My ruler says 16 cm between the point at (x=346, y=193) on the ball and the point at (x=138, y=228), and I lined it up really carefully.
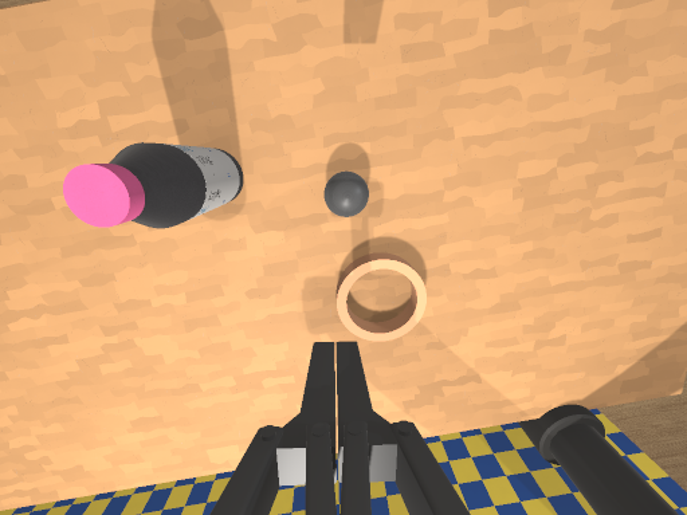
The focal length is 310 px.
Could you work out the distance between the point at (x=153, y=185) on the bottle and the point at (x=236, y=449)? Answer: 28.3 cm
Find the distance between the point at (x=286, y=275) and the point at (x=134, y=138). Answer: I get 14.2 cm.
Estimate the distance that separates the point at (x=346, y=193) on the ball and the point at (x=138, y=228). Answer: It comes to 16 cm.
